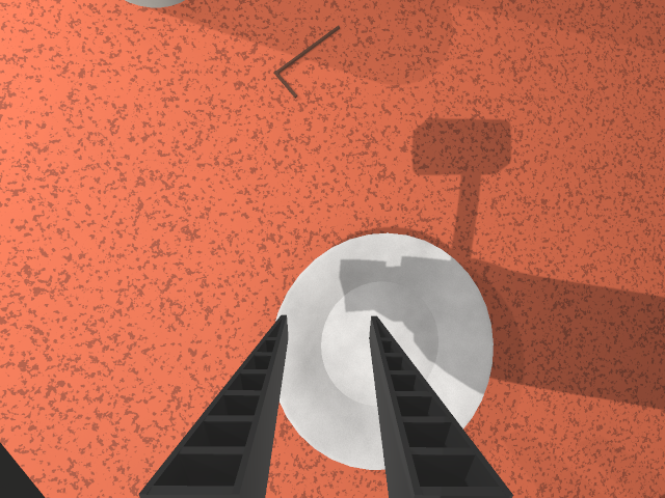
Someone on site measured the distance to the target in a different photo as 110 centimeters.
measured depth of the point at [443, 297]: 23.9 centimeters
